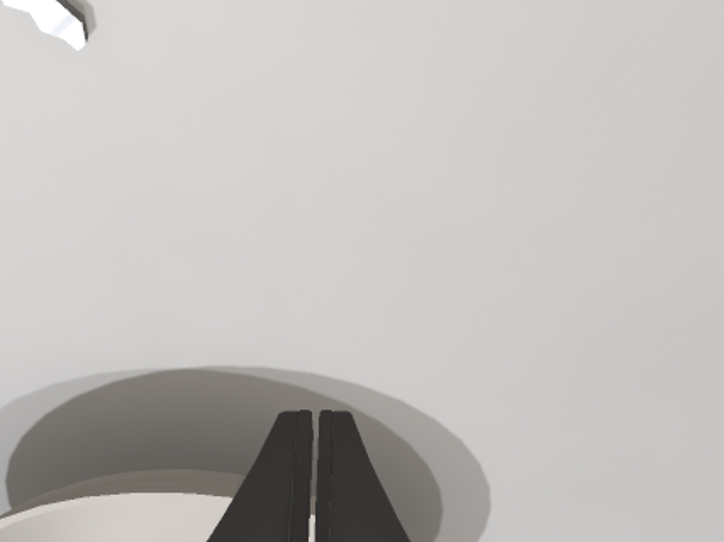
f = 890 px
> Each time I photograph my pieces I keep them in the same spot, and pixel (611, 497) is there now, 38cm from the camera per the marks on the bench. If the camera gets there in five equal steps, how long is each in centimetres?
7.6
